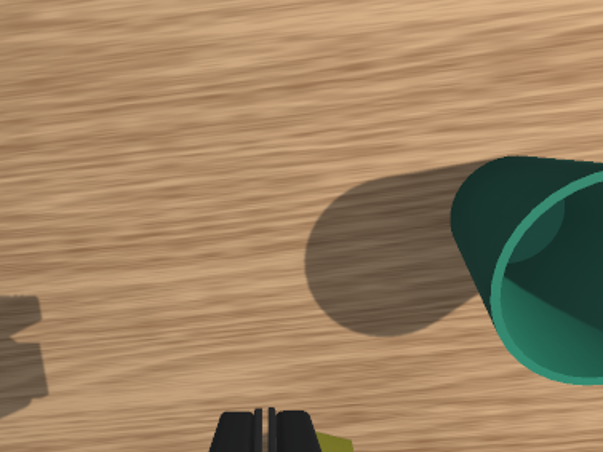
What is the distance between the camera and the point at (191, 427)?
~27.2 cm
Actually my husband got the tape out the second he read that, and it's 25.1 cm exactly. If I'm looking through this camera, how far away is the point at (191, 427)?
25.1 cm
